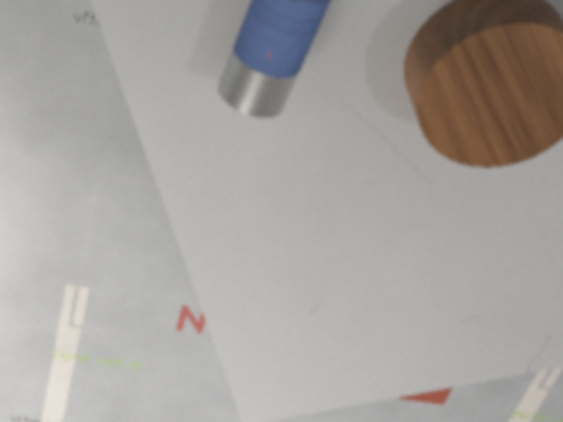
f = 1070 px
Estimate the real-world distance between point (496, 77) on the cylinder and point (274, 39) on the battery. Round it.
3 inches
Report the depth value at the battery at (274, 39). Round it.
15 inches
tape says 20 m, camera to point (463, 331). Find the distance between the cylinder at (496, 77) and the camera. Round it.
16 inches
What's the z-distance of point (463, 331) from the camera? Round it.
It looks closer to 20 inches, so I'd double-check that 20 m.
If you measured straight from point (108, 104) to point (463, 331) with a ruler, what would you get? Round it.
8 inches
